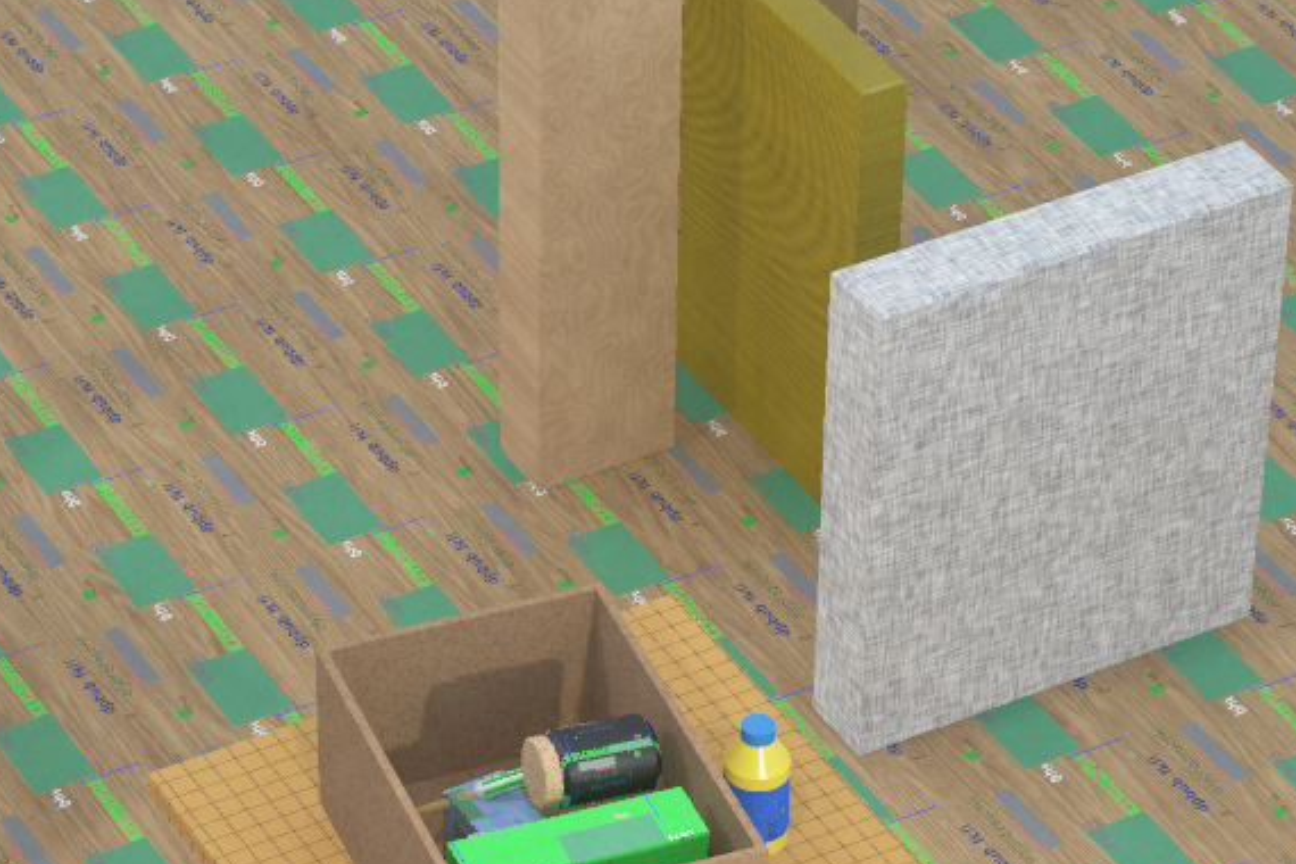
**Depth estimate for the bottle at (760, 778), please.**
5 metres.

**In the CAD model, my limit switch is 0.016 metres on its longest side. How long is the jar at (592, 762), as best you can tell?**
I'd put the jar at (592, 762) at 0.11 metres.

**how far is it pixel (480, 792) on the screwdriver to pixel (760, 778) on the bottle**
I get 0.24 metres.

